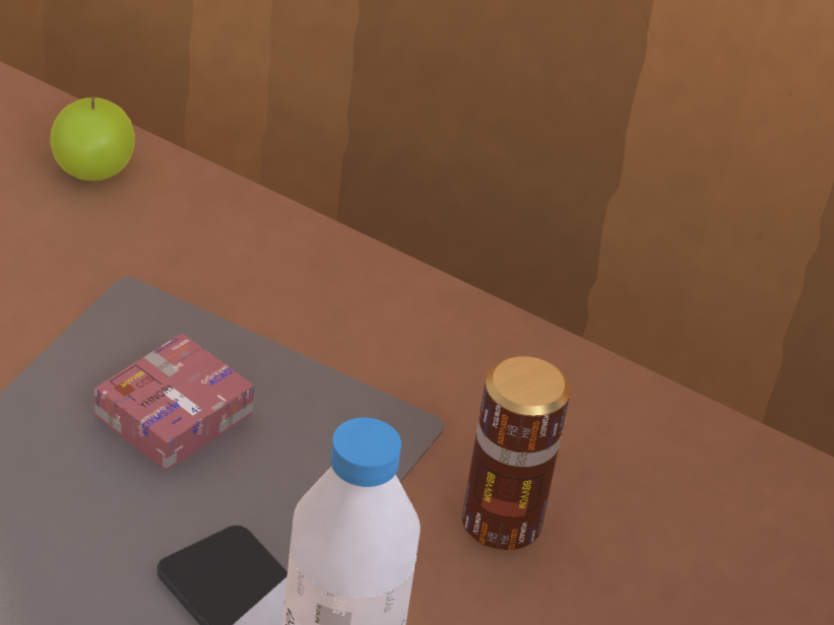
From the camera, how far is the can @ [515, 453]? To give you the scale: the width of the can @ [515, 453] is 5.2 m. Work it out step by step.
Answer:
5.2 m can't be right, so I'll go by the picture.
Real size ≈ 5.2 cm
Opposite edges: (474, 445), (555, 461)
Size in pixels = √((555 - 474)² + (461 - 445)²) = 83 px
Focal length ≈ 2340 px
Distance from the camera = focal length × real size / size in pixels = 2340 × 5.2 / 83 = 146.6 cm
